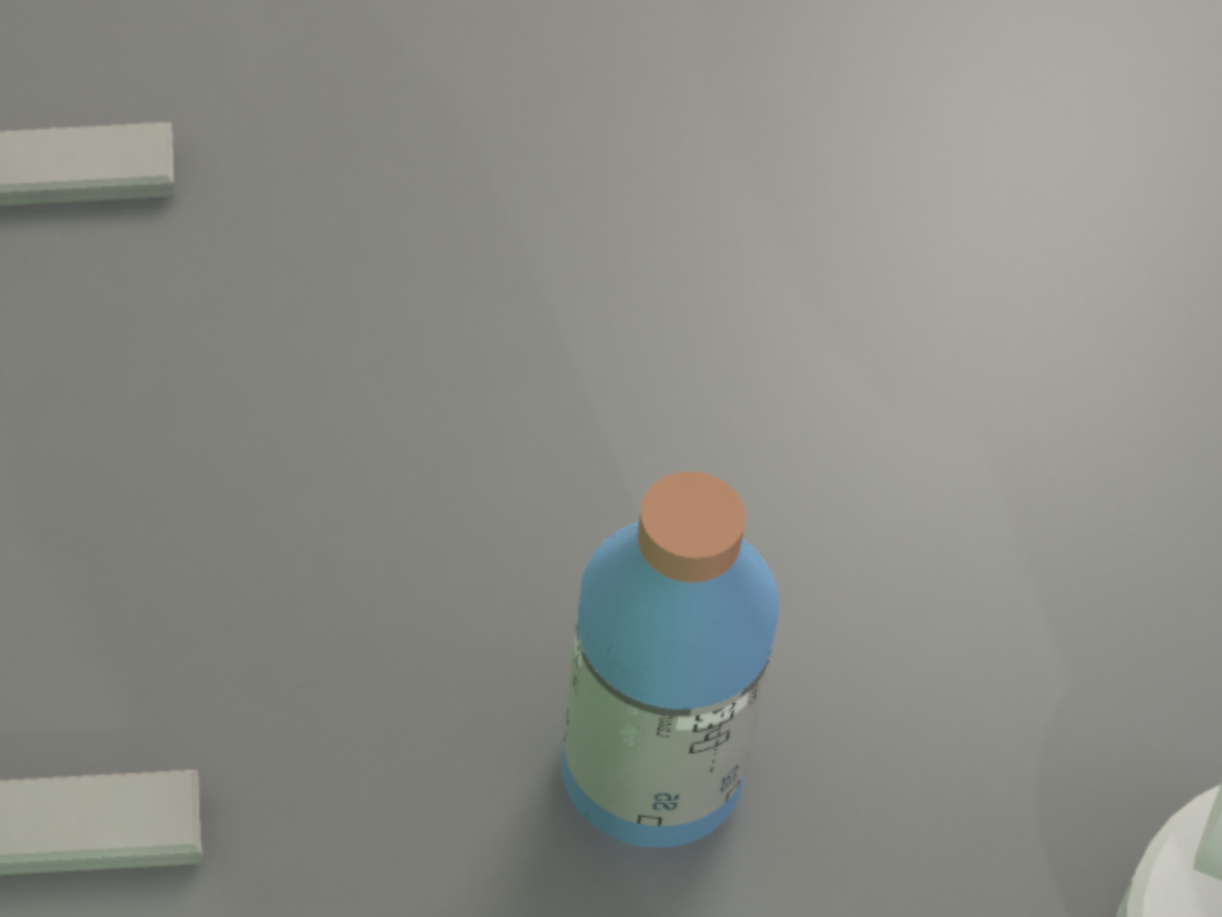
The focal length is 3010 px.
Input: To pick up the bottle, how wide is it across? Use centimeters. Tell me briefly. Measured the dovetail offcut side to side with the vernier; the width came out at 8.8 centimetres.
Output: Looks like 5.7 centimetres.
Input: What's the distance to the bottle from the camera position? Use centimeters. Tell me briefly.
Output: Looks like 88.3 centimetres.
